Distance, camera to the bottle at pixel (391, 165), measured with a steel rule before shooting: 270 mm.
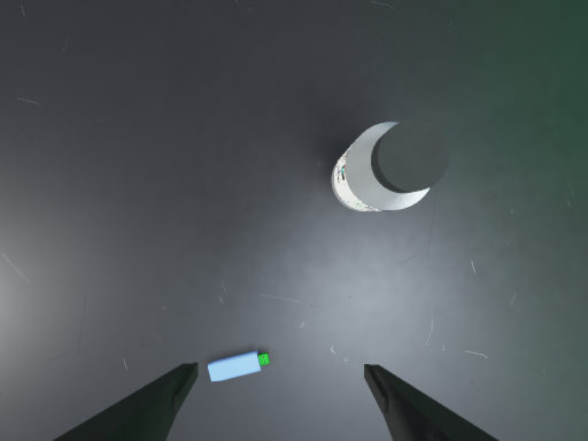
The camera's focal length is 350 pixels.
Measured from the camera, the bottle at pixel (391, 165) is 270 mm away.
